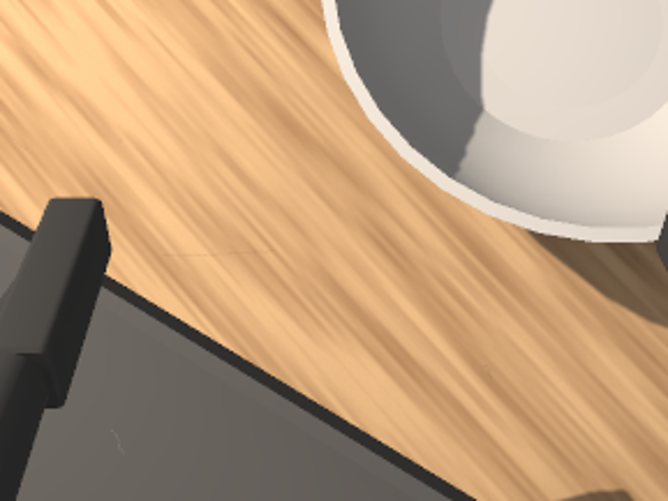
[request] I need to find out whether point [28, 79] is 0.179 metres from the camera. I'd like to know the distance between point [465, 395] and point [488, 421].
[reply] 0.008 metres
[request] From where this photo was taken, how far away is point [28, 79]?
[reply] 0.223 metres
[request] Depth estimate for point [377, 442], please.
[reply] 0.204 metres
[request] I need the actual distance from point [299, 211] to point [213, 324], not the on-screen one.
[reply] 0.037 metres
